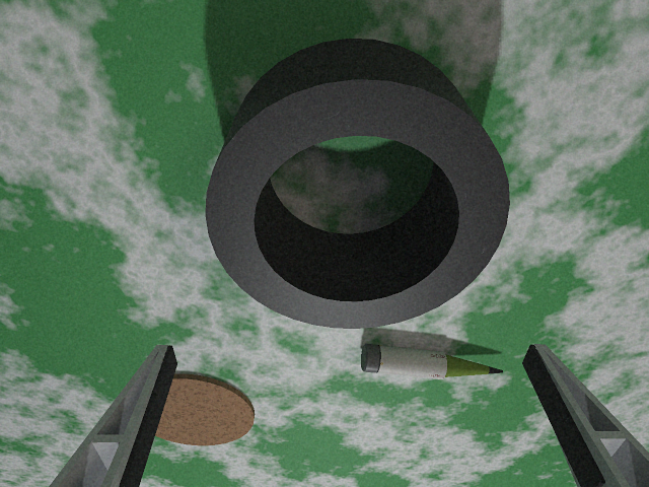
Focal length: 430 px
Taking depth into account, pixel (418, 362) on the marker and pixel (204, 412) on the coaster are 16.7 cm apart.
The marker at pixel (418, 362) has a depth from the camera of 26.8 cm.
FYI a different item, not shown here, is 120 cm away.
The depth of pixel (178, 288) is 24.8 cm.
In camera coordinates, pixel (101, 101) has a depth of 18 cm.
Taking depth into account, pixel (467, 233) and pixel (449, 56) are 7 cm apart.
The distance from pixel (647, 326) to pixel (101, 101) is 32.4 cm.
